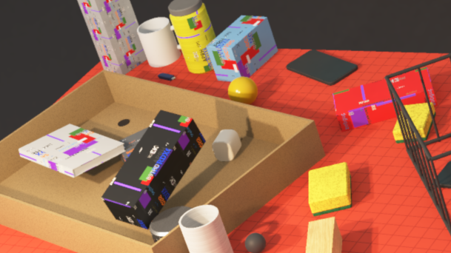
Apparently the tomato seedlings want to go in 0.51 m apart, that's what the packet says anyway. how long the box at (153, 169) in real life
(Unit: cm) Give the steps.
Distance ≈ 303.7 cm
Endpoints: (119, 220), (188, 118)
Size in the image = √((188 − 119)² + (220 − 118)²) = 123 px
Focal length ≈ 1760 px
Physical size = distance × size in the image / focal length = 303.7 × 123 / 1760 = 21.2 cm
